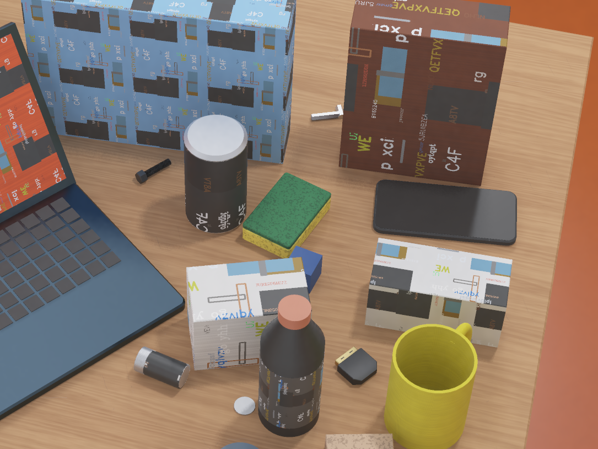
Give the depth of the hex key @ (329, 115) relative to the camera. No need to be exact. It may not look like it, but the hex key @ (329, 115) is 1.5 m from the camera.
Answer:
1.5 m.
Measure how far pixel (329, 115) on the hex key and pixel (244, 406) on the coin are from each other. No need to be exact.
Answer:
0.3 m.
